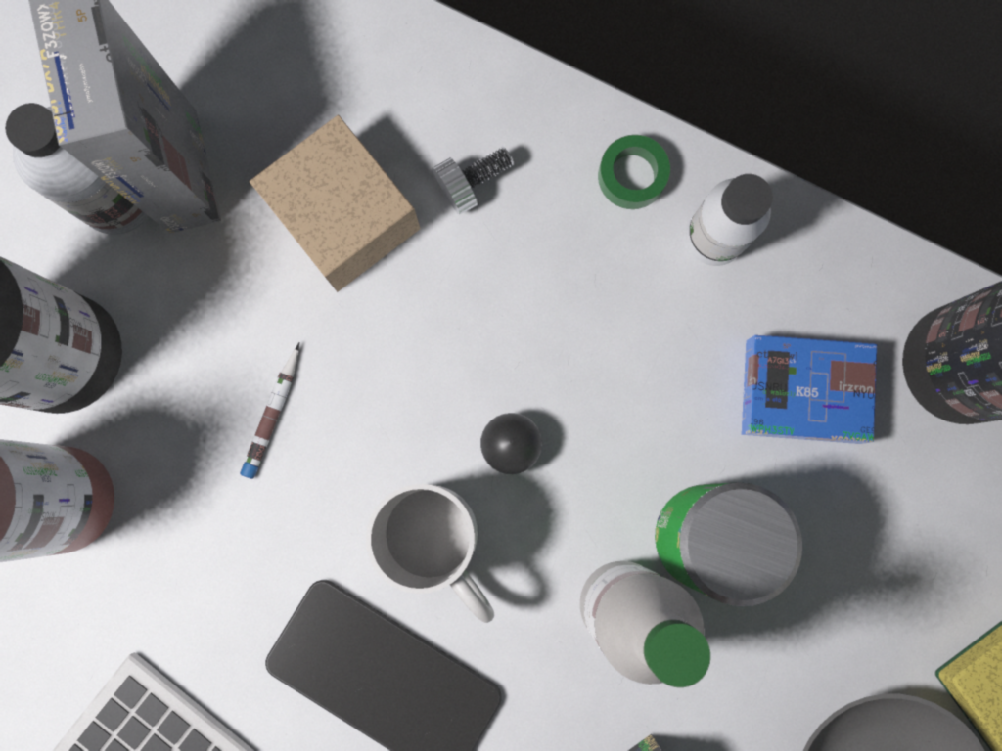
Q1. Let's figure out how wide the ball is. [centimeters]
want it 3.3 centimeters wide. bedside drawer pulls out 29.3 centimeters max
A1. 4.1

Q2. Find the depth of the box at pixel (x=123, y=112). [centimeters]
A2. 56.3

